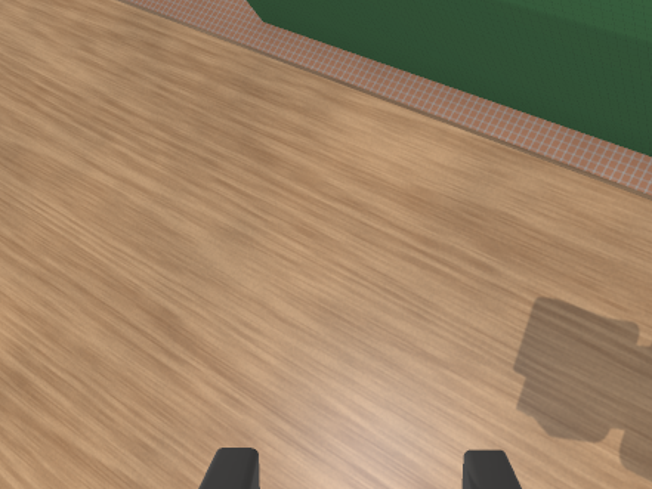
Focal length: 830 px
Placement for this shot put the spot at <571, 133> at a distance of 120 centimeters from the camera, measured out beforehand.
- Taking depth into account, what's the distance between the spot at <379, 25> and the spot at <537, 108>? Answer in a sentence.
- The direct distance between the spot at <379, 25> and the spot at <537, 108> works out to 26.9 centimeters.
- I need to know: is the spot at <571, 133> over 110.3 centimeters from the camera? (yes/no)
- Yes.
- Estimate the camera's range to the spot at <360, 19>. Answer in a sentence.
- The spot at <360, 19> is at a depth of 126.9 centimeters.
